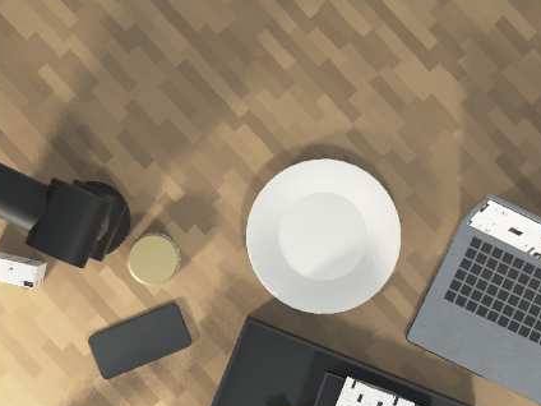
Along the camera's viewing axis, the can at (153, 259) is 3.57 m out.
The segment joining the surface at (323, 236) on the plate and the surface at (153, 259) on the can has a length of 0.28 m.
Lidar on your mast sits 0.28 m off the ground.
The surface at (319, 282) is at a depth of 3.61 m.
